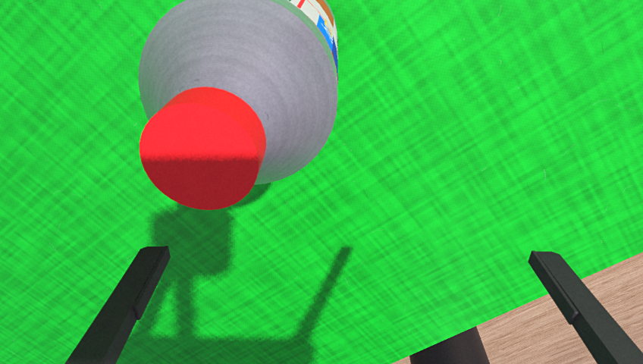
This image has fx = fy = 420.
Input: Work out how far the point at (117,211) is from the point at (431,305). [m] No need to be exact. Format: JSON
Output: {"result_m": 0.25}
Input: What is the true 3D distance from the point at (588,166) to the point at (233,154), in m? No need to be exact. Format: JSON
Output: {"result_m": 0.26}
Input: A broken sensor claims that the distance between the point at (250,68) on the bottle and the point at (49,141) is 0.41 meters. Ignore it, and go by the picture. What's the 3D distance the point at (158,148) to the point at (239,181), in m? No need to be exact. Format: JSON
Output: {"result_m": 0.02}
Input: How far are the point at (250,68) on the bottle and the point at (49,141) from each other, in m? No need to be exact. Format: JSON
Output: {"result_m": 0.23}
